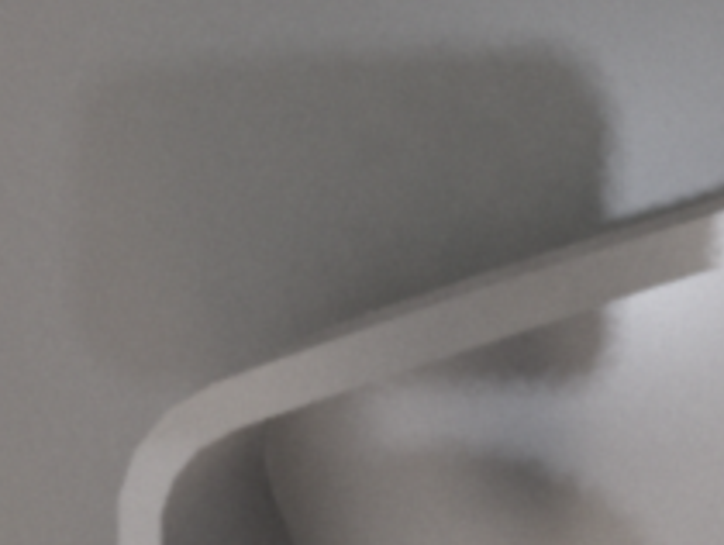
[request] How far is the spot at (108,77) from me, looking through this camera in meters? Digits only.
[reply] 0.134
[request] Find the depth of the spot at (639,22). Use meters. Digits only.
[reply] 0.118
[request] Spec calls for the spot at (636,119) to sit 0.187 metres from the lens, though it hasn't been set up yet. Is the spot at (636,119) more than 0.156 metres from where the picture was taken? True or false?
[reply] False
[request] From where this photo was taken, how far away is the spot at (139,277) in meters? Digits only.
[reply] 0.134
